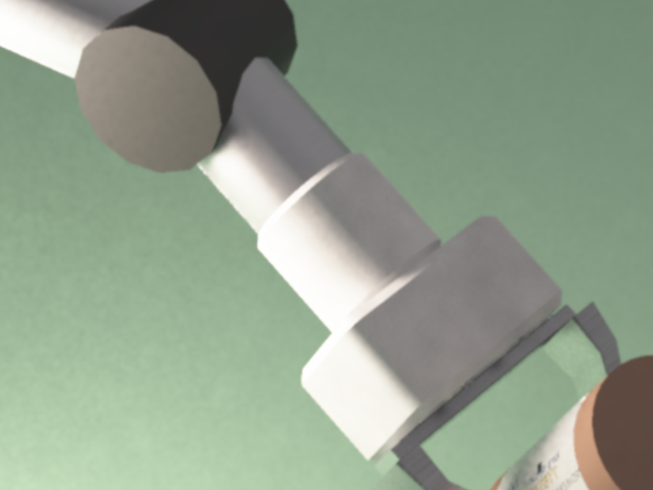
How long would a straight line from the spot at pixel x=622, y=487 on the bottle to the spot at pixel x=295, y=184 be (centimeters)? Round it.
17 cm
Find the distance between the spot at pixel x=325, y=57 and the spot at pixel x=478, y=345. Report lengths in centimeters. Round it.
78 cm
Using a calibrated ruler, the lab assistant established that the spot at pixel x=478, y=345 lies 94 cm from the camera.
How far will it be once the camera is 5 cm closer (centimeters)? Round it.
89 cm
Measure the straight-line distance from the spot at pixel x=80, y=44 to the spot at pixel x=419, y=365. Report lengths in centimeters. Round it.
18 cm
